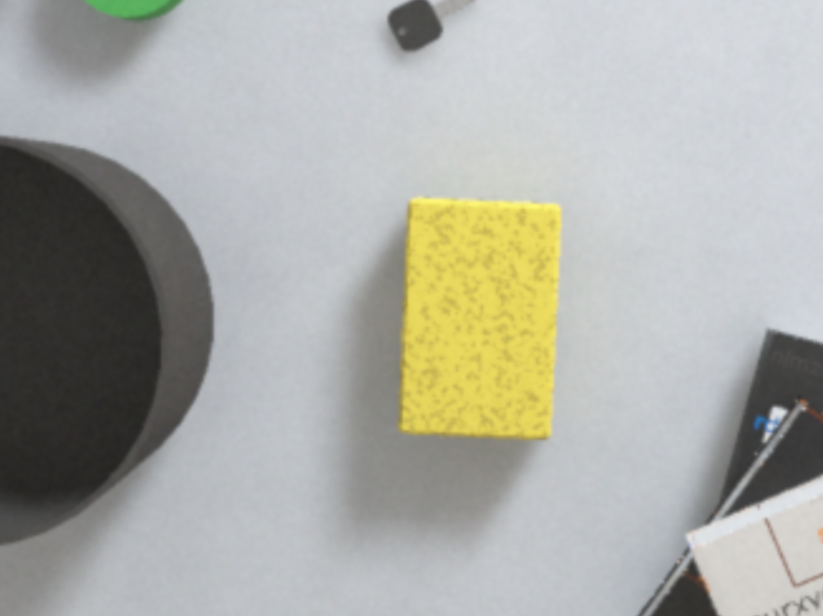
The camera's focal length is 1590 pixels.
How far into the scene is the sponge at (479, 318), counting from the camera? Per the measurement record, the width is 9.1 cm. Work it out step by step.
Actual size = 9.1 cm (as stated)
Opposite edges: (404, 315), (555, 322)
Apparent size = √((555 − 404)² + (322 − 315)²) = 151 px
Distance from the camera = focal length × actual size ÷ apparent size = 1590 × 9.1 ÷ 151 = 95.8 cm
